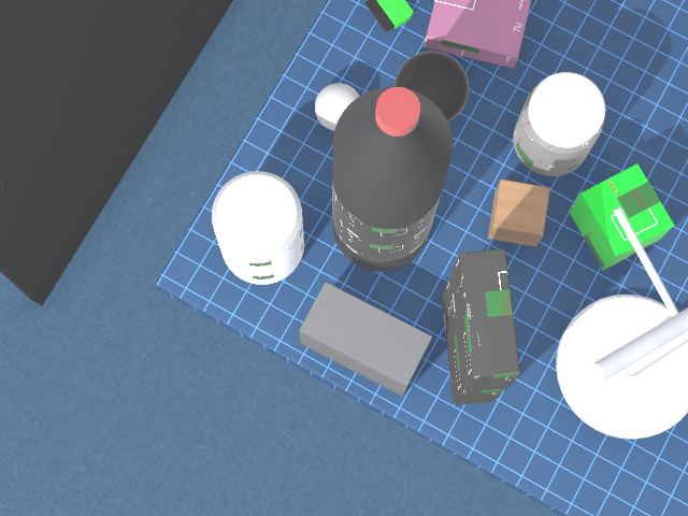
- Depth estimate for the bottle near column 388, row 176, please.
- 967 mm.
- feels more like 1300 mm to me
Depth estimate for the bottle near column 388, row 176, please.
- 967 mm.
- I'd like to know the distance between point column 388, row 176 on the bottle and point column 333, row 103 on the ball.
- 252 mm.
